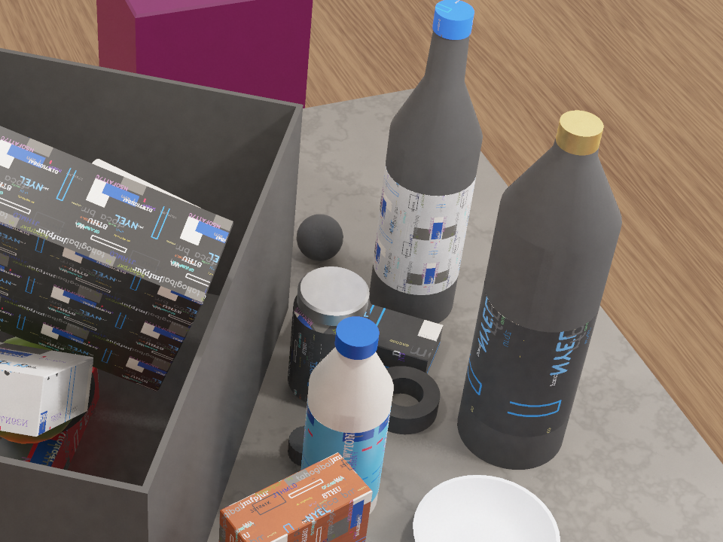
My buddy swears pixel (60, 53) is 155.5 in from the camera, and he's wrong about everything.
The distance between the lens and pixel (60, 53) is 119.4 in.
